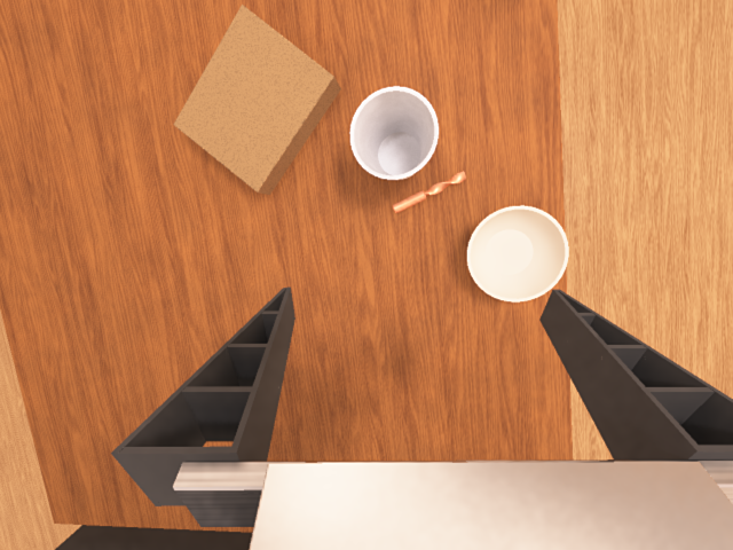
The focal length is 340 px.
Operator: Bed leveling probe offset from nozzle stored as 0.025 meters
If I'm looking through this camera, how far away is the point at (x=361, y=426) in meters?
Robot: ~0.413 meters
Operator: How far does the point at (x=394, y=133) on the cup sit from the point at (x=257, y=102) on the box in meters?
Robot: ~0.144 meters
